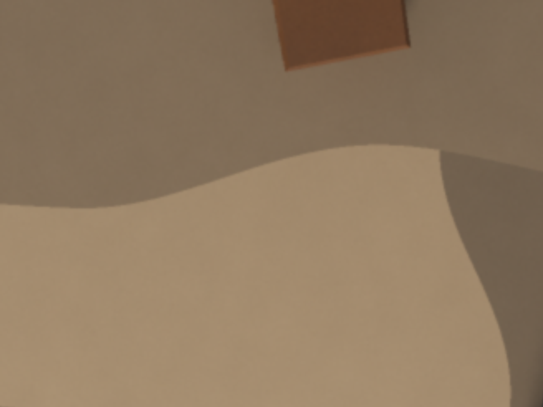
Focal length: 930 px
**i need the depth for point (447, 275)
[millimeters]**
181 mm

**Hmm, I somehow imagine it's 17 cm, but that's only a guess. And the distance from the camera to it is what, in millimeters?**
181 mm

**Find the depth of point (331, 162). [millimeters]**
173 mm

